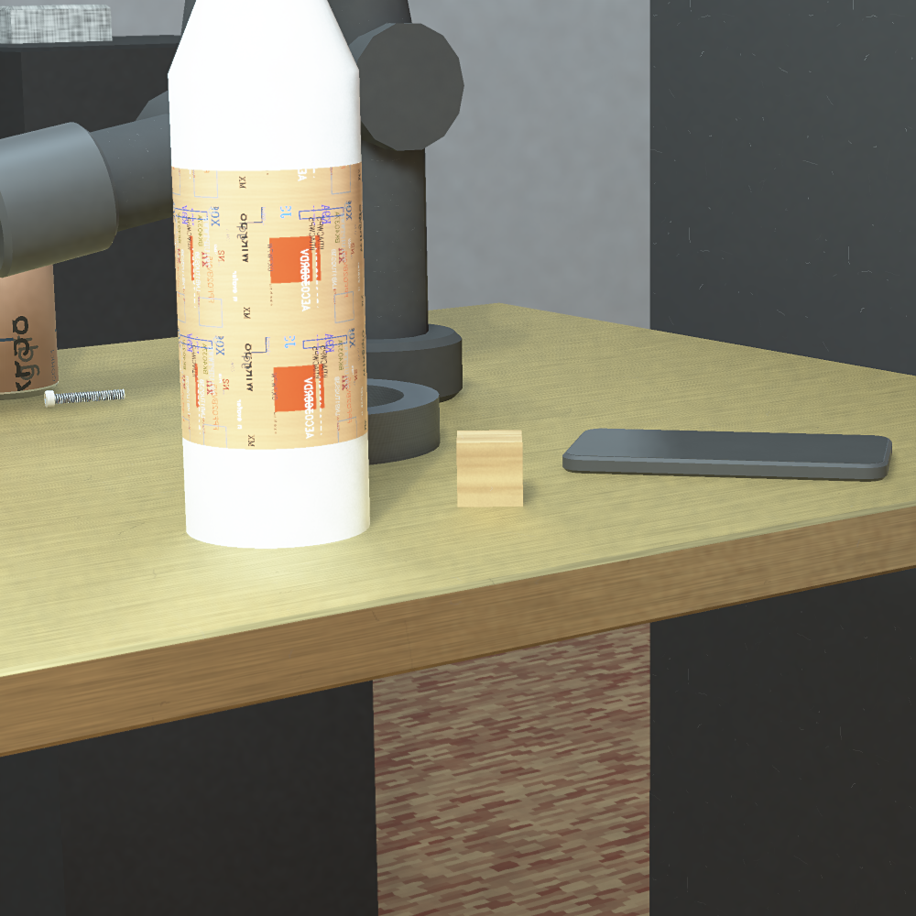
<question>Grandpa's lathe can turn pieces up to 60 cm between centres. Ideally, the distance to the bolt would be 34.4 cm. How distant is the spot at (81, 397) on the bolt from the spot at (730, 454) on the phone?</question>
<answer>38.2 cm</answer>
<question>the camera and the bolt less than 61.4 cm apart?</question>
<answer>no</answer>
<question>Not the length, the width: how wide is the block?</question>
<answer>2.8 cm</answer>
